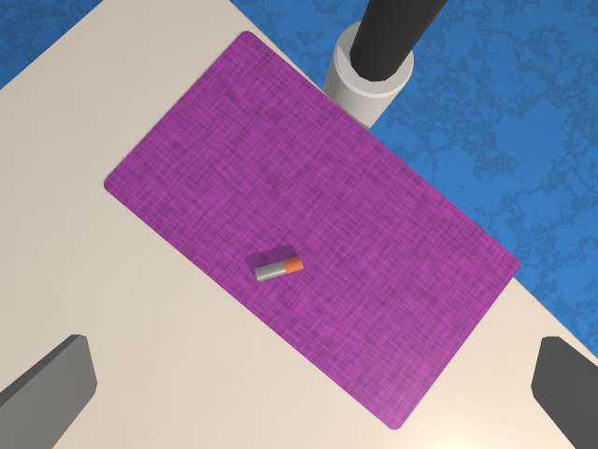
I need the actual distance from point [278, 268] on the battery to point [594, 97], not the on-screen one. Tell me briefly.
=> Estimated: 1406 millimetres.
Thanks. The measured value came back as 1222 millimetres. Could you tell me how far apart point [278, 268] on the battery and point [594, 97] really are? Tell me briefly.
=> From what you told me, 1222 millimetres.
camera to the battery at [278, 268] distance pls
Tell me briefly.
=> Depth: 298 millimetres.
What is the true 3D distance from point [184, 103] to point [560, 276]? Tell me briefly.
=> Straight line: 1104 millimetres.
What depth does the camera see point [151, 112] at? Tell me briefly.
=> 312 millimetres.
